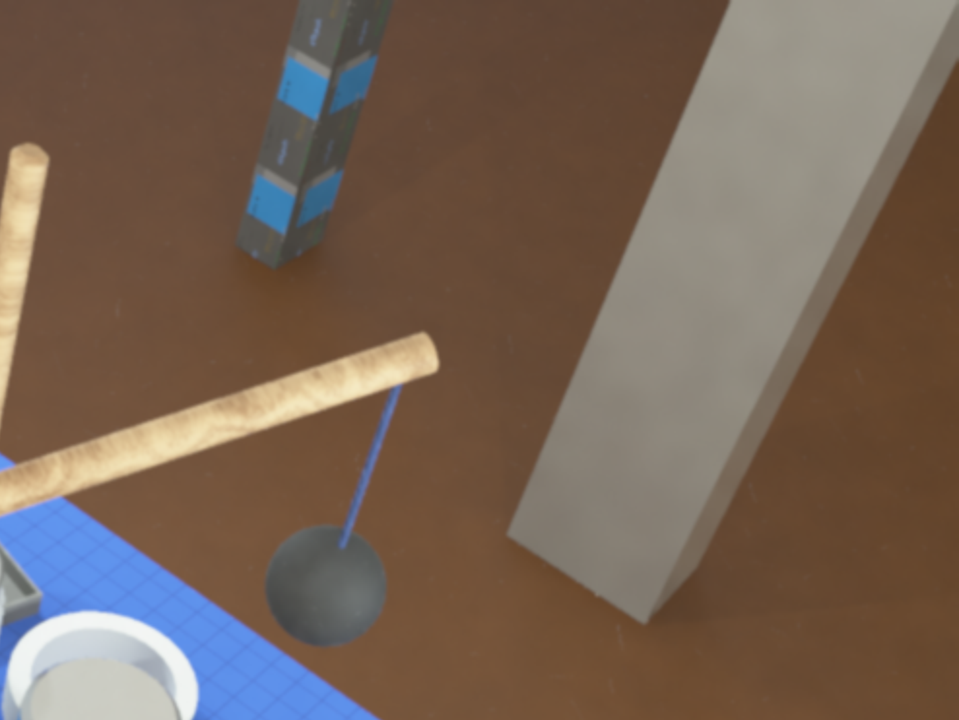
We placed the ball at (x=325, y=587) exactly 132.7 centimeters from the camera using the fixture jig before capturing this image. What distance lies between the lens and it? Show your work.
Depth ~ 132.7 cm, as given
No estimate is needed, so the answer is 132.7 cm.
